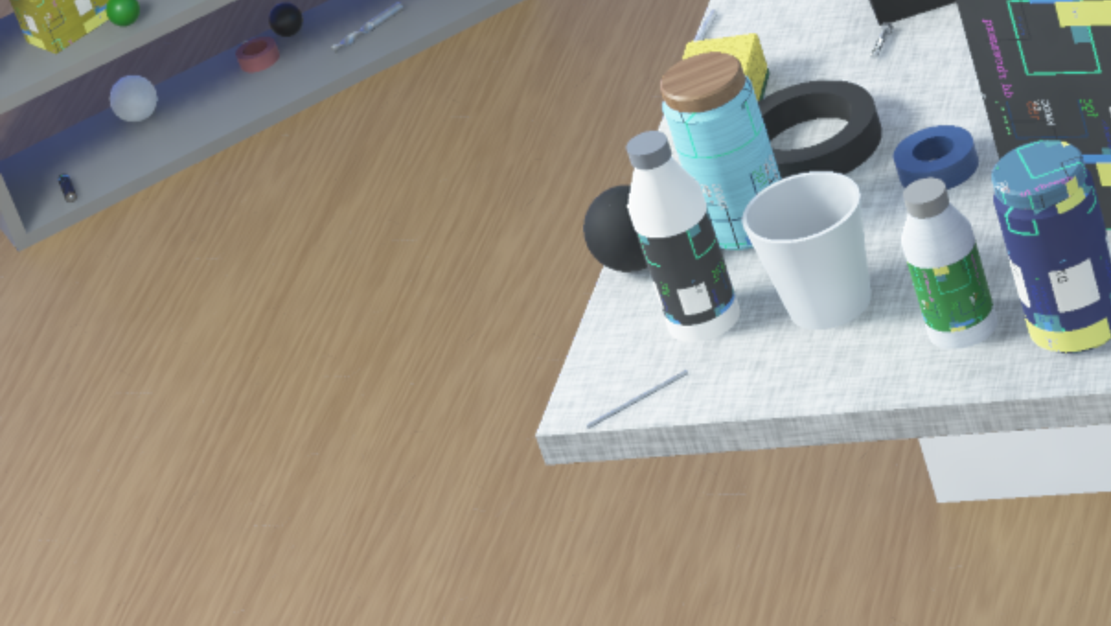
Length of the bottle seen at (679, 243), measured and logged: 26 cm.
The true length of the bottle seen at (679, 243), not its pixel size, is 26 cm.
